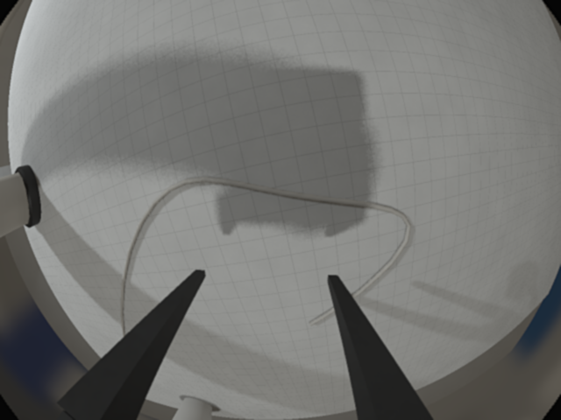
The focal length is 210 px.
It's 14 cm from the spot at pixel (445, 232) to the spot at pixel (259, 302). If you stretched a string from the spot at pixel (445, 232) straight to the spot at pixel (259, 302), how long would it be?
14 cm
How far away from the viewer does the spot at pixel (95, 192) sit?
~11.2 cm
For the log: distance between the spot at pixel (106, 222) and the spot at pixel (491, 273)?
~34.9 cm
